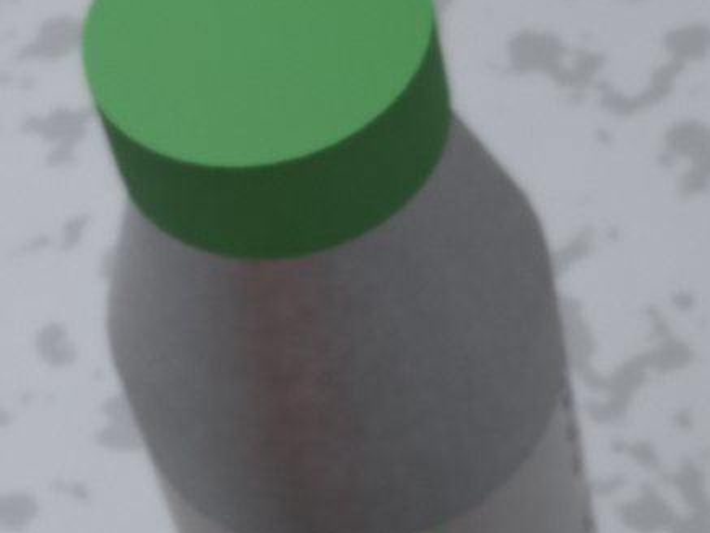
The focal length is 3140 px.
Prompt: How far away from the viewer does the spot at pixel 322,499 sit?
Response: Approx. 28.7 centimetres

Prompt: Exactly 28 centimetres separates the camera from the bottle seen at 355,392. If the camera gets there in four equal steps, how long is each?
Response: 7 centimetres

